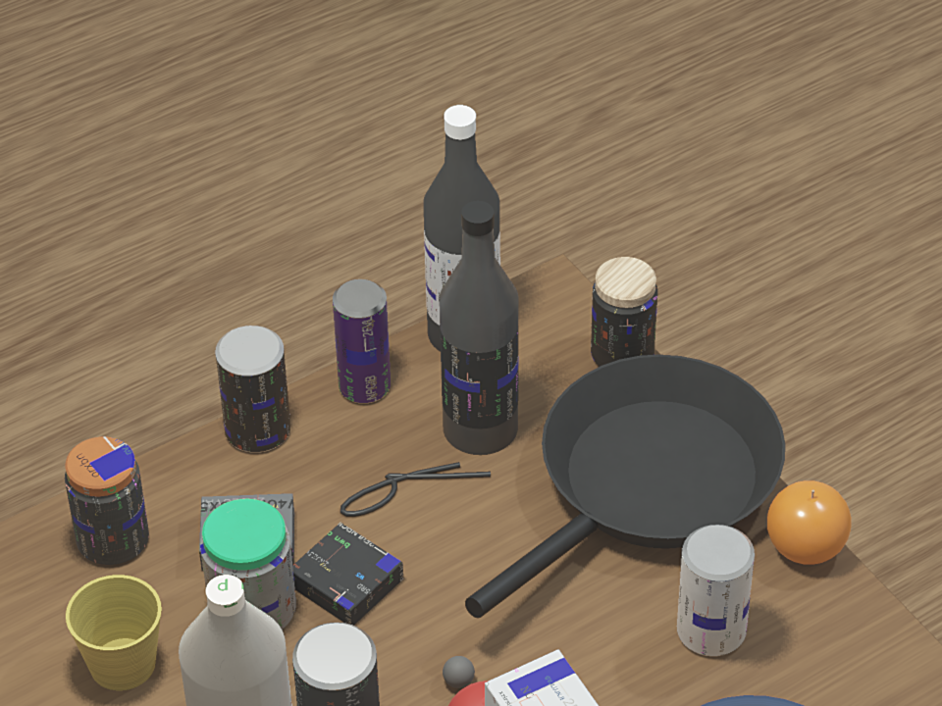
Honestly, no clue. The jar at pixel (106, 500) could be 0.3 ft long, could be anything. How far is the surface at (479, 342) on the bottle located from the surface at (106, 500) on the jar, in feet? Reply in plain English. roughly 1.2 ft
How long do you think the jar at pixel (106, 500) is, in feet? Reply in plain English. 0.4 ft, roughly.
